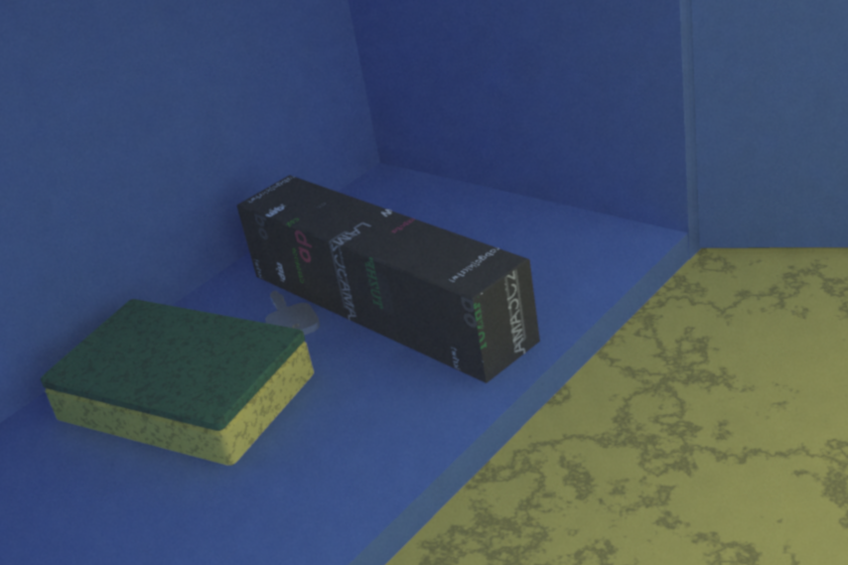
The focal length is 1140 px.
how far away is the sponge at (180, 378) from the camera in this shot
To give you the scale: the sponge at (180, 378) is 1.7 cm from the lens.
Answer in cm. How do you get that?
1.7 cm can't be right, so I'll go by the picture.
True size: about 11.7 cm
Opposite edges: (60, 359), (288, 401)
Apparent size = sqrt((288 - 60)^2 + (401 - 359)^2) = 232 px
Depth = focal length * true size / apparent size = 1140 * 11.7 / 232 = 57.5 cm
